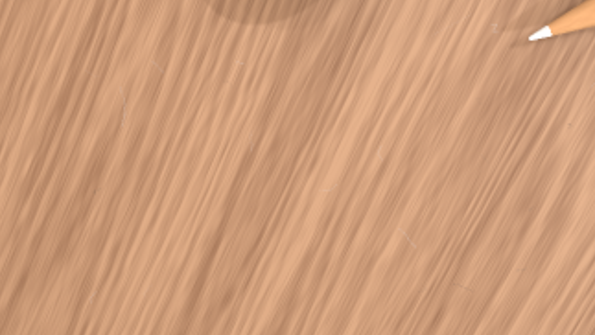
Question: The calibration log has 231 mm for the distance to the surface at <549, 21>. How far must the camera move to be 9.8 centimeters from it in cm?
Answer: 13.3 centimeters

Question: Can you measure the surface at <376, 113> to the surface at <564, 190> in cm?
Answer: 6 centimeters

